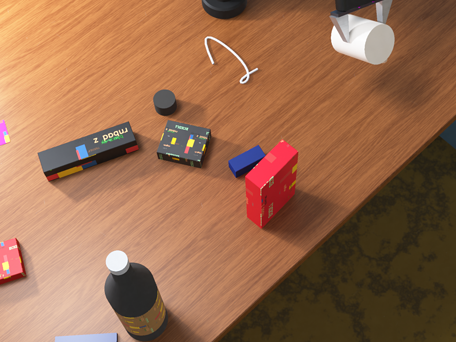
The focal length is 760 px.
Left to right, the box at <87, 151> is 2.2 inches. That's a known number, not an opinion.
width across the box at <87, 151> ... 2.2 inches
